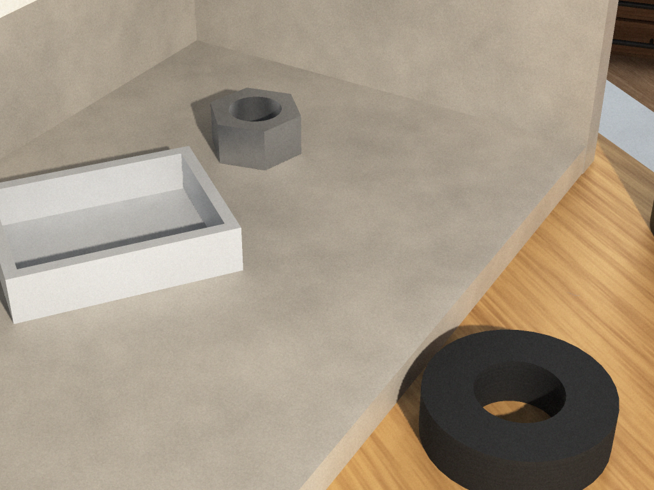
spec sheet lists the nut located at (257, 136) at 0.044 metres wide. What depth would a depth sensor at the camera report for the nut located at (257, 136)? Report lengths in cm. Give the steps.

Physical size = 4.4 cm (as stated)
Edge pixels: (212, 130), (300, 127)
Size in pixels = √((300 − 212)² + (130 − 127)²) = 88 px
Focal length ≈ 1160 px
Depth = focal length × physical size / size in pixels = 1160 × 4.4 / 88 = 58.0 cm
